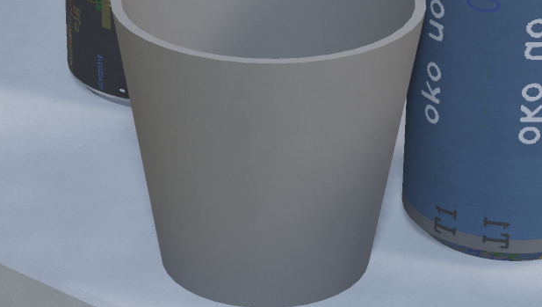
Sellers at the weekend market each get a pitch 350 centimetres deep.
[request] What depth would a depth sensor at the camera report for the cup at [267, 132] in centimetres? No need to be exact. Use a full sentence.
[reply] In camera coordinates, the cup at [267, 132] has a depth of 55 centimetres.
